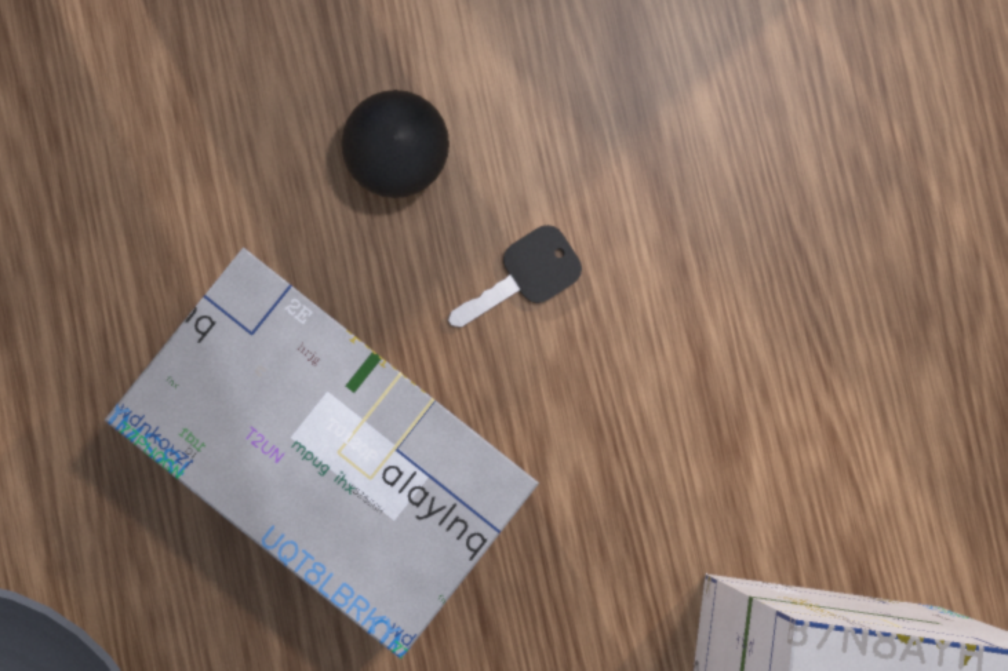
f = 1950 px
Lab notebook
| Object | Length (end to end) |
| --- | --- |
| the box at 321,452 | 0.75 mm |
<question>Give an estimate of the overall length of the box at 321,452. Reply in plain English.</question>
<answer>About 138 mm, going by the photo. Is 0.75 mm a typo?</answer>
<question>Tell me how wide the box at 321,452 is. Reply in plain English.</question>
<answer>I'd put it at 80 mm.</answer>
